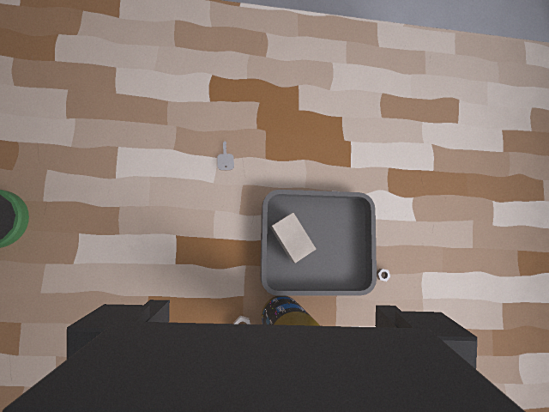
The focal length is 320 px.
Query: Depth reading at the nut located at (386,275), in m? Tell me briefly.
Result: The z-distance from the camera to the nut located at (386,275) is 0.548 m.
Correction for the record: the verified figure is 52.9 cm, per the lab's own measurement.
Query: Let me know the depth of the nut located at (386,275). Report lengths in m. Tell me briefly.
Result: The range from the camera to the nut located at (386,275) is 0.529 m.
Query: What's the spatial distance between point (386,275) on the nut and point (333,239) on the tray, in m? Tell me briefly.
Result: Between point (386,275) on the nut and point (333,239) on the tray, the distance is 0.108 m.
